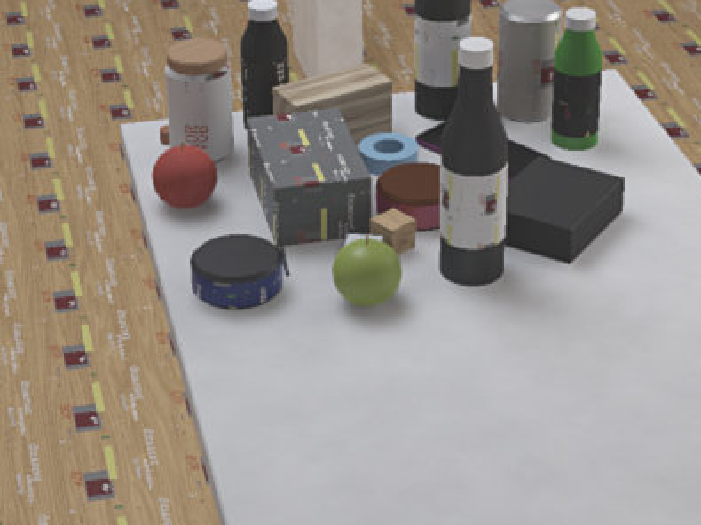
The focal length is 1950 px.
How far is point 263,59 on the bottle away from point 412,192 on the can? 0.25 m.
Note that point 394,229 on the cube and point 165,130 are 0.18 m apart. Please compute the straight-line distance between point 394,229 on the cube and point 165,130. 0.18 m.
